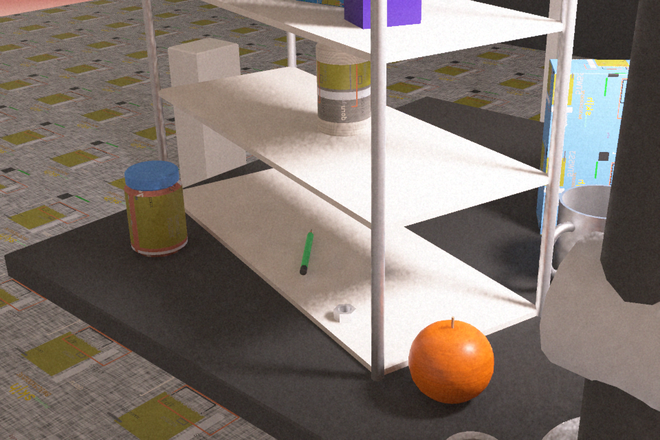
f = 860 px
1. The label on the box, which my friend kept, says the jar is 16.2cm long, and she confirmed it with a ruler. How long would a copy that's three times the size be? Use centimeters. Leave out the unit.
48.6
